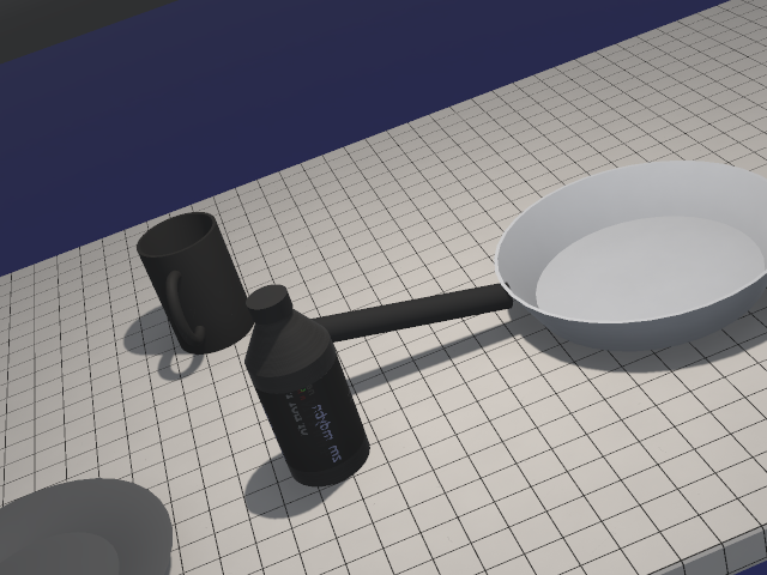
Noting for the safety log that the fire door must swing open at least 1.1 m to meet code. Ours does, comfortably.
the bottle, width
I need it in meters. 0.061
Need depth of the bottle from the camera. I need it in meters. 0.781
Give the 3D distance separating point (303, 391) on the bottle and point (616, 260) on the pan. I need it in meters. 0.326
